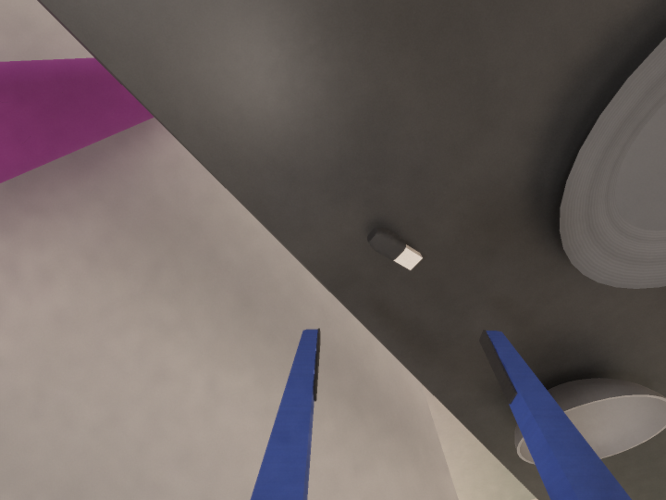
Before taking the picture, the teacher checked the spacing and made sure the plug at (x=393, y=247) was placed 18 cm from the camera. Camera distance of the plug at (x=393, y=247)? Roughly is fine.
The camera is separated from the plug at (x=393, y=247) by 18 cm.
